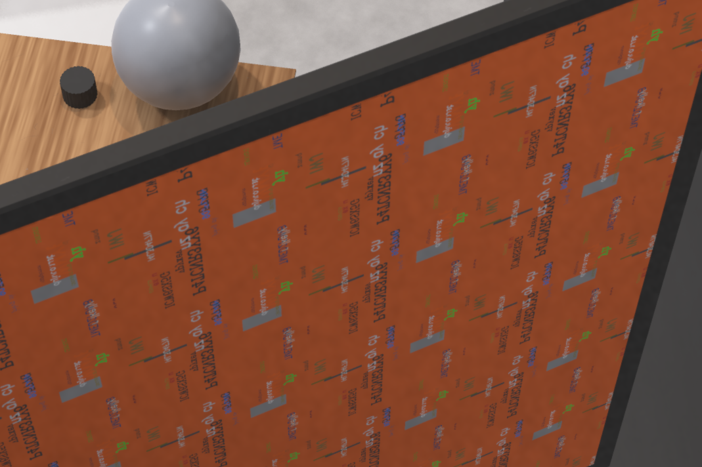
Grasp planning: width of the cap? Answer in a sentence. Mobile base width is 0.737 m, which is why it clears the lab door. The span of the cap from edge to edge is 0.017 m.
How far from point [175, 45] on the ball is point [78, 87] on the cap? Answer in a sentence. Measured point to point, point [78, 87] on the cap and point [175, 45] on the ball are 0.071 m apart.
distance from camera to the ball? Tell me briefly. The ball is at a depth of 0.879 m.
